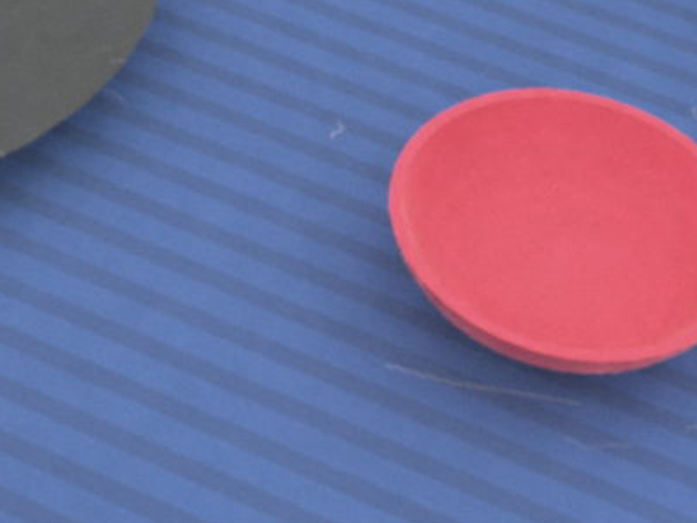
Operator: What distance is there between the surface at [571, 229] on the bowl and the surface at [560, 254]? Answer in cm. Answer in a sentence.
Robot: I'd say 0.9 centimeters.
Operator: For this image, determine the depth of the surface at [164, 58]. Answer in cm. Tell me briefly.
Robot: Looks like 50.8 centimeters.
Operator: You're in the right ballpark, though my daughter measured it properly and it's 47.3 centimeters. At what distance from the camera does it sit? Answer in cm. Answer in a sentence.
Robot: That's given as 47.3 centimeters.
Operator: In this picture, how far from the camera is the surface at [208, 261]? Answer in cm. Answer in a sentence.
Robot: The camera is 42.9 centimeters from the surface at [208, 261].
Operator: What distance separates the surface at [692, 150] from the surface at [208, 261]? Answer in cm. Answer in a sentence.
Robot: I get 11.7 centimeters.
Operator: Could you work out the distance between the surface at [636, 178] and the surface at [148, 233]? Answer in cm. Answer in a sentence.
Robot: I get 11.8 centimeters.
